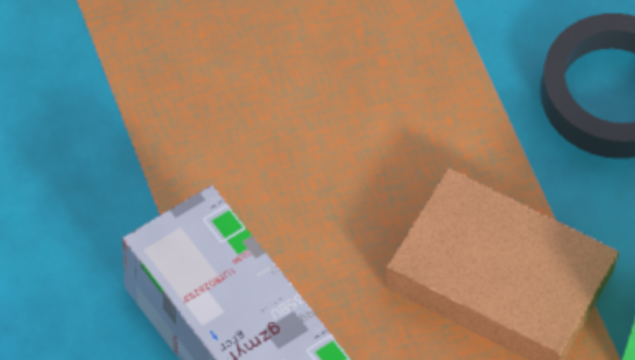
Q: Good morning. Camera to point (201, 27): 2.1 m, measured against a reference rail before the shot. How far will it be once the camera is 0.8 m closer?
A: That would be 1.3 m.
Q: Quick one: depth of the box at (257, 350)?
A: It's 1.87 m away.
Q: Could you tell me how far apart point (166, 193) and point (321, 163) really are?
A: Straight line: 0.12 m.
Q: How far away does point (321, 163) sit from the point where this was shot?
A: That's 2.04 m.
